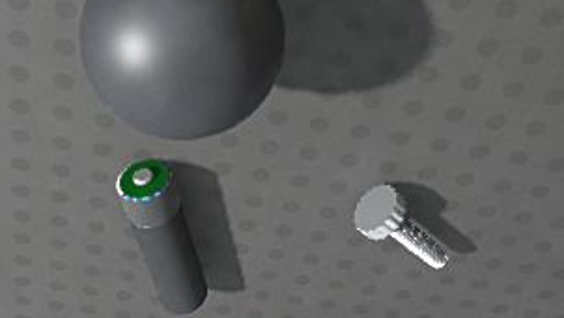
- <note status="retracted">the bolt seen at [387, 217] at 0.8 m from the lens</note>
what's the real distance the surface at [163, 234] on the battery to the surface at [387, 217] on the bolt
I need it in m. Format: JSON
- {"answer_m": 0.058}
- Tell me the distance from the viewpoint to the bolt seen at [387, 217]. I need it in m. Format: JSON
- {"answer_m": 0.195}
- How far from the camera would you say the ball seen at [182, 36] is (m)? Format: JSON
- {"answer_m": 0.128}
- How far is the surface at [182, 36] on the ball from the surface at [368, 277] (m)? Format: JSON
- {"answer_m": 0.128}
